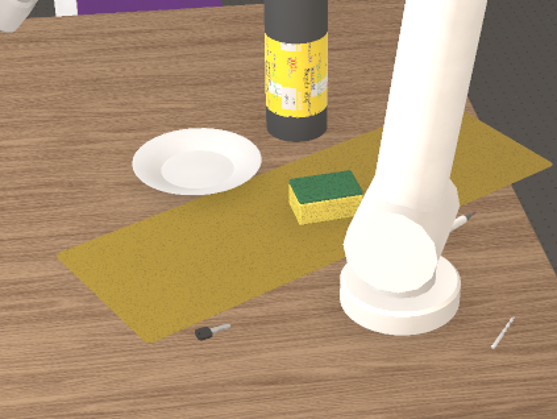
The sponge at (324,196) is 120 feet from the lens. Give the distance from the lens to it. I think there's been a mix-up: it looks like 5.9 feet, not 120 feet.
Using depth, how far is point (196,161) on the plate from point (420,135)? 1.7 feet.
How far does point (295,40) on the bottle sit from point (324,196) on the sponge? 0.8 feet.
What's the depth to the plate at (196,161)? 6.4 feet.
